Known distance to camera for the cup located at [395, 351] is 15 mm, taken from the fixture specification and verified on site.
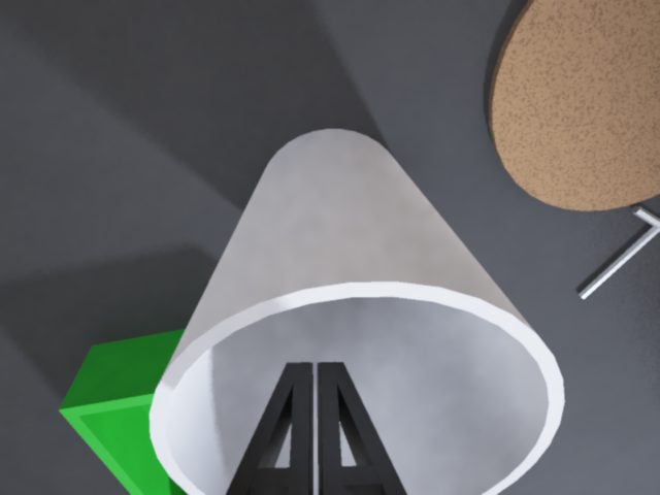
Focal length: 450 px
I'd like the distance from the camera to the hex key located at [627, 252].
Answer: ~20.3 cm
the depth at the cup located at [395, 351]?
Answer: I think there's been a mix-up: it looks like 15.2 cm, not 15 mm.
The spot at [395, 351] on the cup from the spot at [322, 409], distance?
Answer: ~6.9 cm
